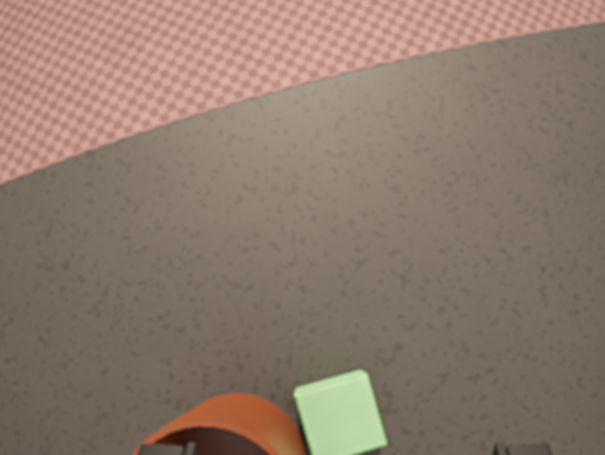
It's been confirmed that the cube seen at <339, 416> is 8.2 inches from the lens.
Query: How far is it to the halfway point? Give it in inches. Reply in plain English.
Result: Going by the figure you gave, it's 4.1 inches.
